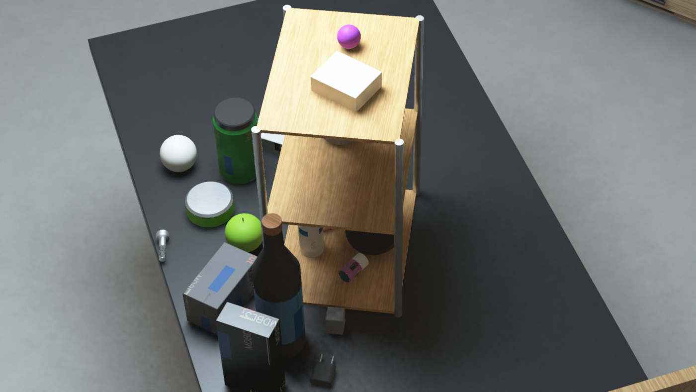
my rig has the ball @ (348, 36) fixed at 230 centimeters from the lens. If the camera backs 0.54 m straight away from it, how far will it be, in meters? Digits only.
2.84
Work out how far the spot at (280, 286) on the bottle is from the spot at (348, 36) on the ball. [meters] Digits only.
0.4
